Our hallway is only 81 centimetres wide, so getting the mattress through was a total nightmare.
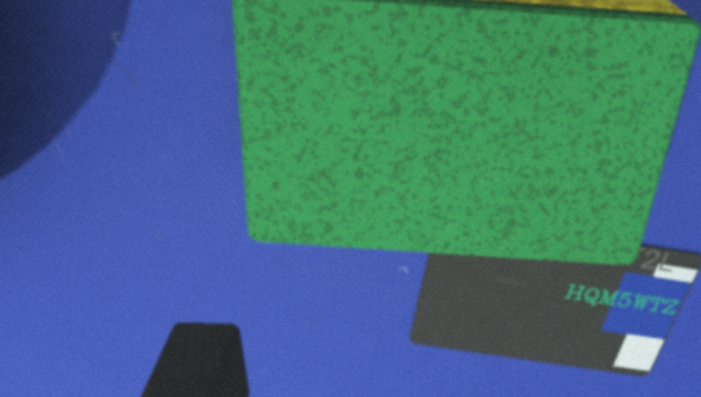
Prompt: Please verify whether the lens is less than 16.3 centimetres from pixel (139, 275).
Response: No.

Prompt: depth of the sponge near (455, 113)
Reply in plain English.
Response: The distance from the camera to the sponge near (455, 113) is 14.9 centimetres.

